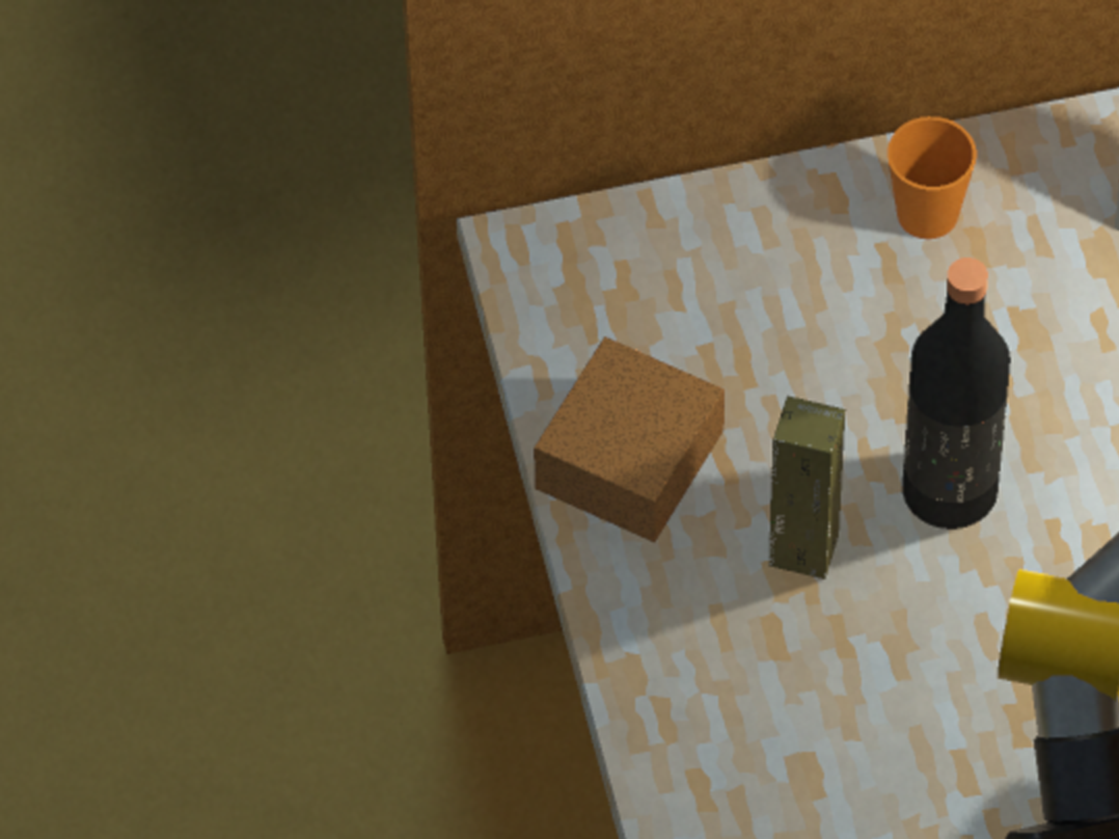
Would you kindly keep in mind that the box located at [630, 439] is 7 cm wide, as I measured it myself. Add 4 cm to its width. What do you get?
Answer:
11 cm
